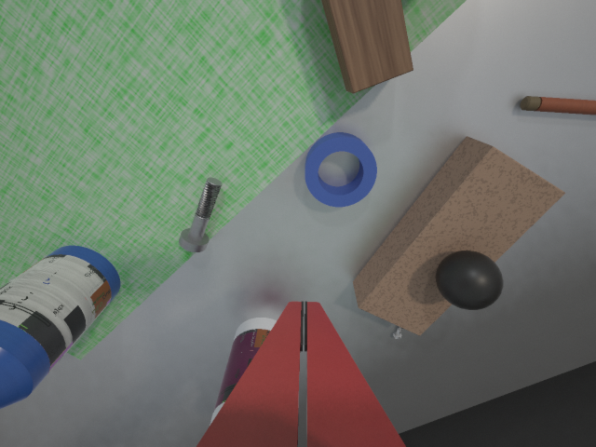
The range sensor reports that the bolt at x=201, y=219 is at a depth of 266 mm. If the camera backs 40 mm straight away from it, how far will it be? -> 306 mm
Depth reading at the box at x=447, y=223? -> 237 mm
